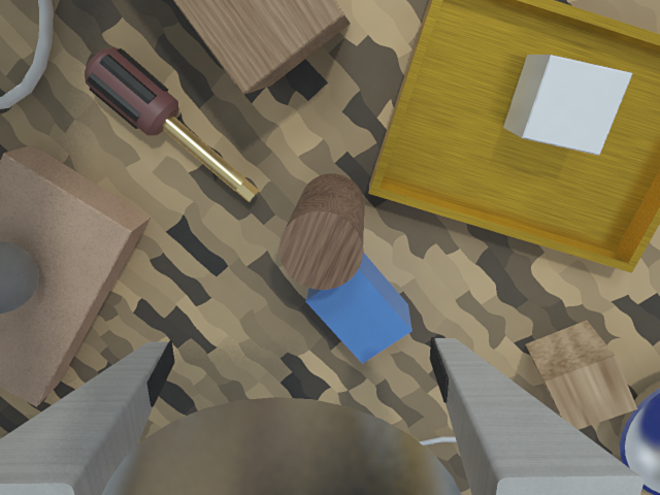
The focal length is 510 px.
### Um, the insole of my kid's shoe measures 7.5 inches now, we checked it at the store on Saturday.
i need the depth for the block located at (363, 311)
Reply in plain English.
11.3 inches.

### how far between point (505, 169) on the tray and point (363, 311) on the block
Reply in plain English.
The distance is about 4.4 inches.

